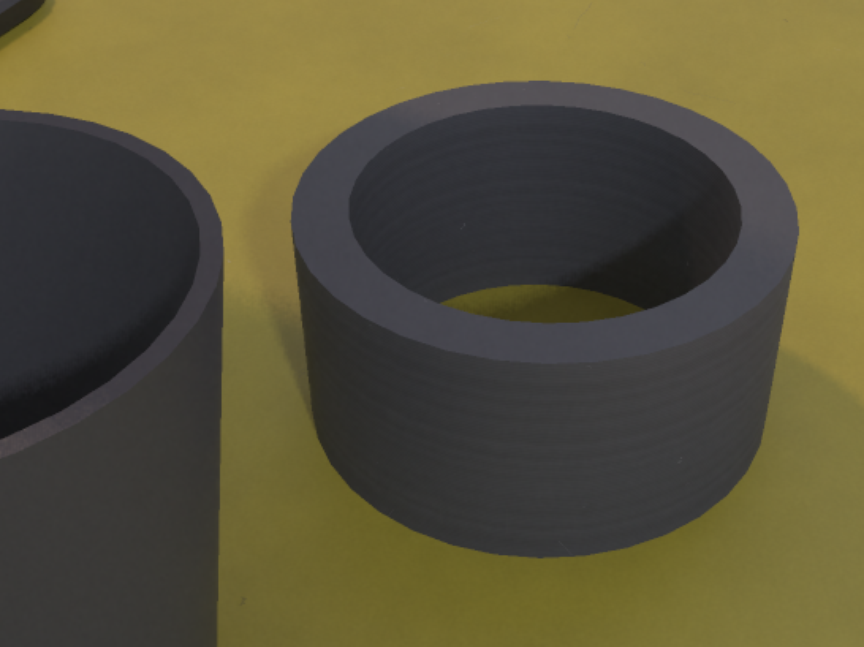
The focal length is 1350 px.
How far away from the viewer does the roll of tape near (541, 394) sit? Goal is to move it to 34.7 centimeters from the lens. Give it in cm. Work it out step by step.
Physical size ≈ 8.9 cm
Opposite edges: (303, 319), (782, 319)
Size in the image = 782 − 303 = 479 px
Depth = focal length × physical size / size in the image = 1350 × 8.9 / 479 = 25.1 cm
